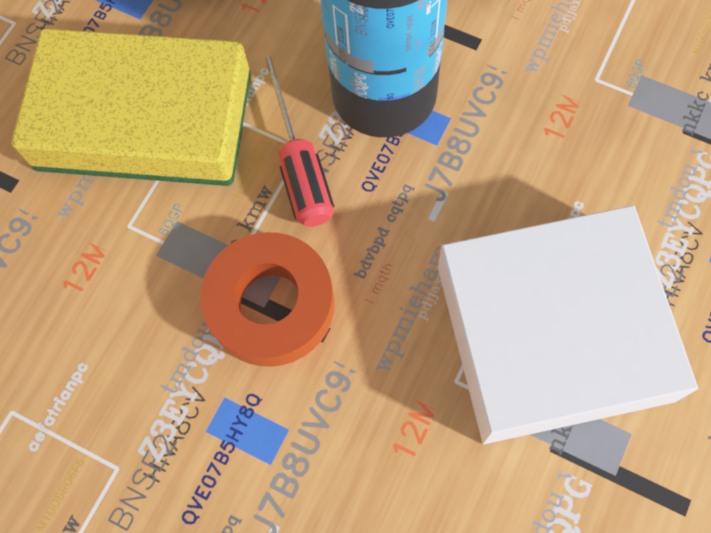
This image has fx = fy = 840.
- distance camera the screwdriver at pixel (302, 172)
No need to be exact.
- 44 cm
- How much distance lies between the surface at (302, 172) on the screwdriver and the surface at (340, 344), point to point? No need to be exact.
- 9 cm
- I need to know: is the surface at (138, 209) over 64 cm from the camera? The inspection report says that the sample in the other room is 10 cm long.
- No
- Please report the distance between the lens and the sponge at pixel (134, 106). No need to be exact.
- 45 cm
